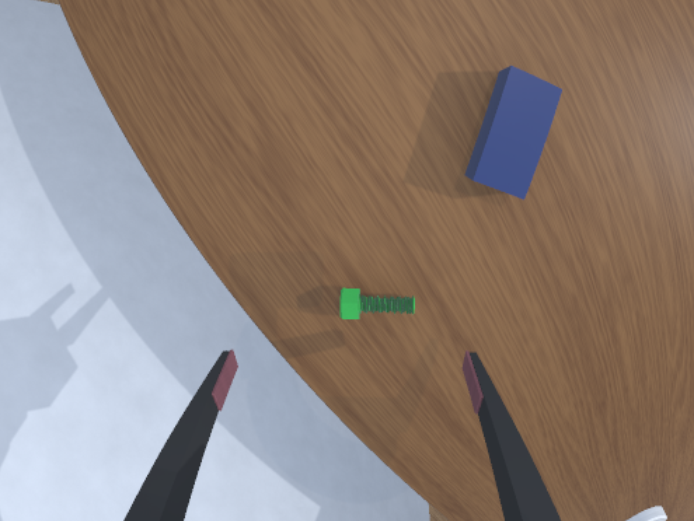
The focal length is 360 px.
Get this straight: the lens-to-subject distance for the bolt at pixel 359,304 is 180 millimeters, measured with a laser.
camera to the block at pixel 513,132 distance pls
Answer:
136 millimeters
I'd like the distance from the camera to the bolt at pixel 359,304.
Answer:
180 millimeters
